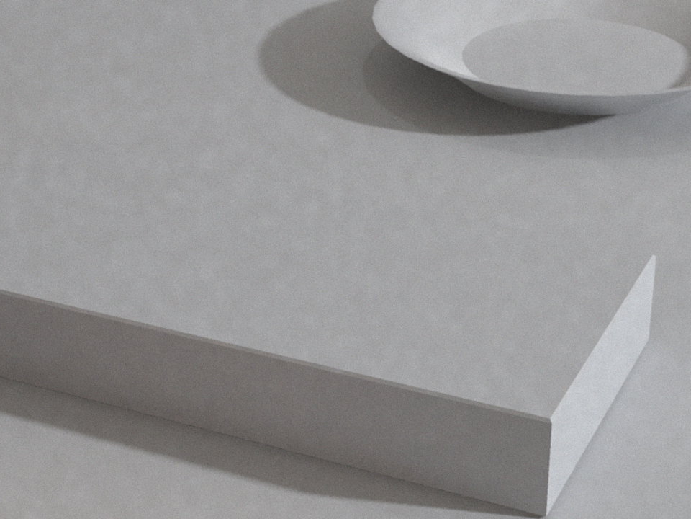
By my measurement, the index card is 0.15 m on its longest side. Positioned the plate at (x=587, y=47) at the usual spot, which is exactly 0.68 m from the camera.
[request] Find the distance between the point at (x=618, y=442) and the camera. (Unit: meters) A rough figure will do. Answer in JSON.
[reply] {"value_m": 0.43}
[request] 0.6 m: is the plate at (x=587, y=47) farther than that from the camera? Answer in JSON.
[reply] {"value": true}
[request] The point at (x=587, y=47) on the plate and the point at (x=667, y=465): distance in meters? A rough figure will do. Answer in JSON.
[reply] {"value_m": 0.29}
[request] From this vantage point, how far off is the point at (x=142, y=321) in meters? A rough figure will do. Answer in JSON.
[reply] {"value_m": 0.44}
